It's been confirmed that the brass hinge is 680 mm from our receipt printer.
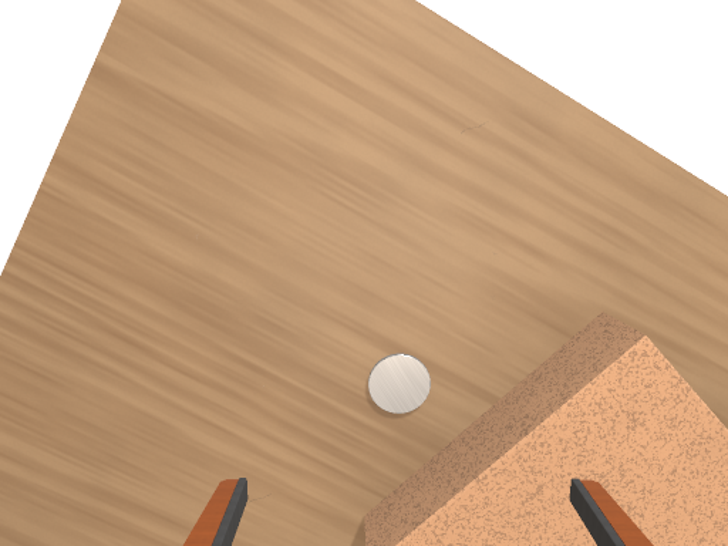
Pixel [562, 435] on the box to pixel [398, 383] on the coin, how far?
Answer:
Around 57 mm
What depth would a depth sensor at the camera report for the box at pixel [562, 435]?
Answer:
Around 159 mm
